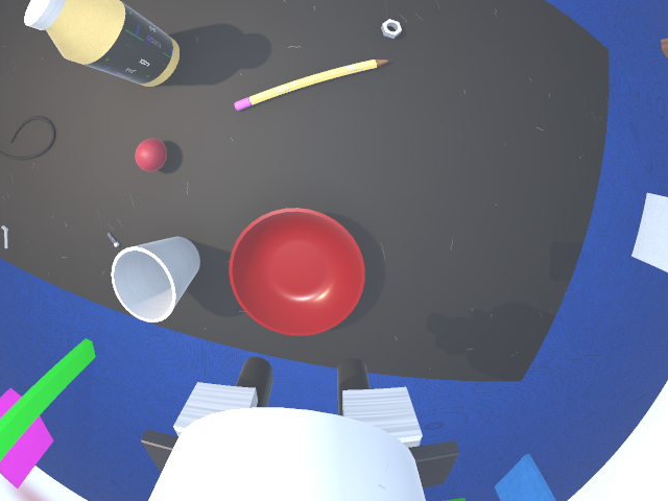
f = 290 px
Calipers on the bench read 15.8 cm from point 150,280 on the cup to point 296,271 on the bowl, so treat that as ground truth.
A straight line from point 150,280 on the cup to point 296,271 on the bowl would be 15.8 cm long.
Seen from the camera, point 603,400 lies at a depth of 150.3 cm.
